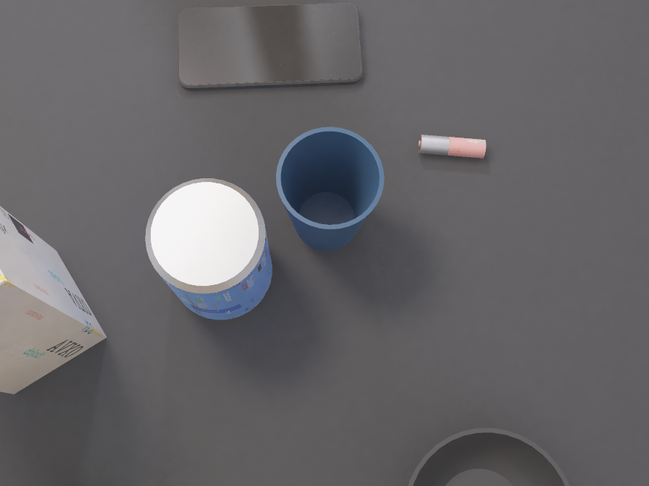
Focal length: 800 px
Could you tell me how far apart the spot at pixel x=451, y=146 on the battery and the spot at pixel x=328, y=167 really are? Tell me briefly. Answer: Around 10.5 centimeters, point to point.
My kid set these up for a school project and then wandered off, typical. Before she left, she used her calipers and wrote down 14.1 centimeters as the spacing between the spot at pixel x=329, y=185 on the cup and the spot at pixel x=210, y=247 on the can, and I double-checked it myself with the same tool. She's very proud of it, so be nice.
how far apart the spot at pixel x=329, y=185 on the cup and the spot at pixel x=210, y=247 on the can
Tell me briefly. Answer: 14.1 centimeters
